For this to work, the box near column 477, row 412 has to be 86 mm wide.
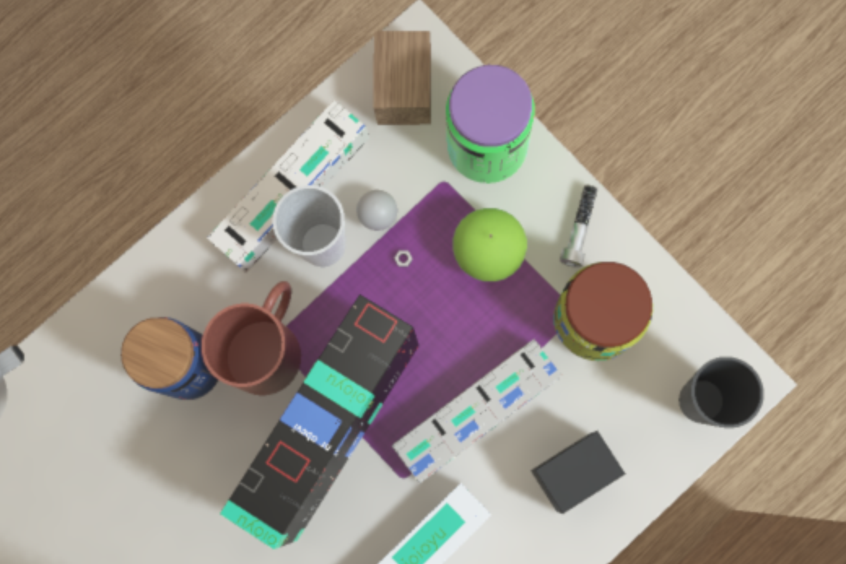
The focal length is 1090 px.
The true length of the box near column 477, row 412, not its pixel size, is 174 mm.
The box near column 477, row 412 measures 46 mm across.
